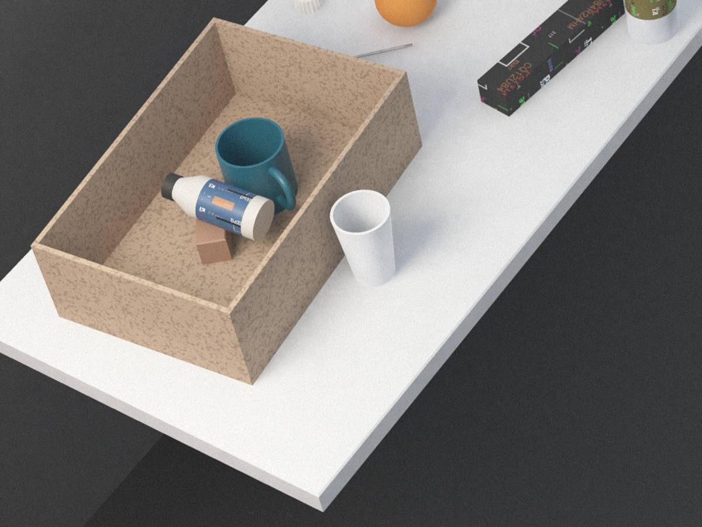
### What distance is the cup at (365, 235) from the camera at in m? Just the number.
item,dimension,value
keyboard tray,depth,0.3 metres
2.69

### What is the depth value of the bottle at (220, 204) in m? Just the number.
2.77

